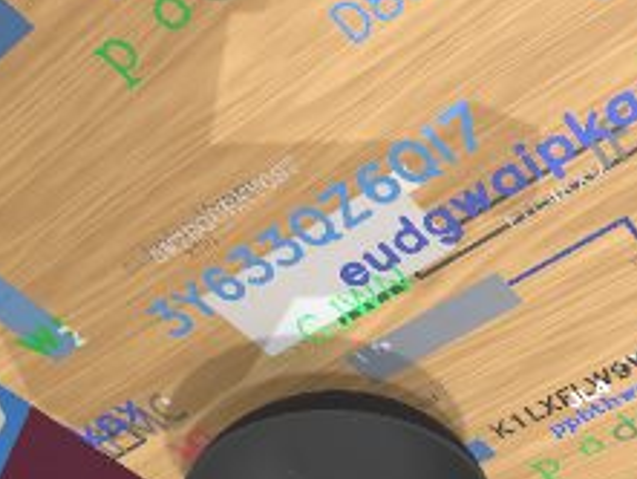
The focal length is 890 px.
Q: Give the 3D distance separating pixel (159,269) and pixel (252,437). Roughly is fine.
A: 10 centimetres
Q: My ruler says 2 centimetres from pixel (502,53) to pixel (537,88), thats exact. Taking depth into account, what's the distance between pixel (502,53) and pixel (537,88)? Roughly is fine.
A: 2 centimetres
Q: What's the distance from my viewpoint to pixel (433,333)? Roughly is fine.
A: 41 centimetres
